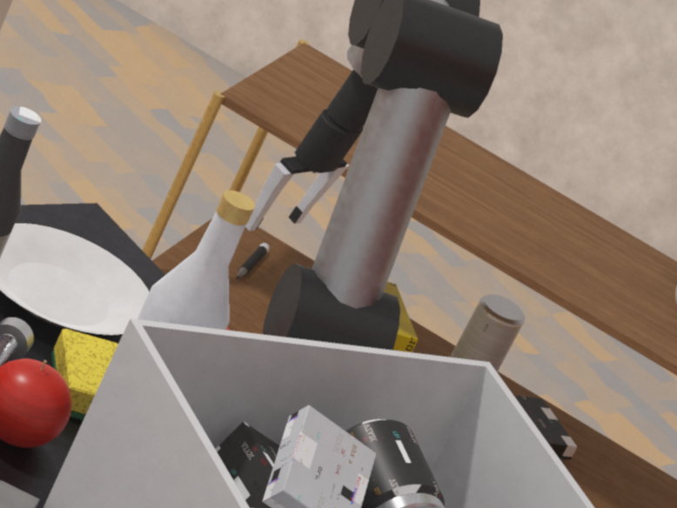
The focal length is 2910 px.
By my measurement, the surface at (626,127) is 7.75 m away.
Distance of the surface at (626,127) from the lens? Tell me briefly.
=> 7.75 m from the camera.
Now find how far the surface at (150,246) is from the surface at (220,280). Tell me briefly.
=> 1.7 m
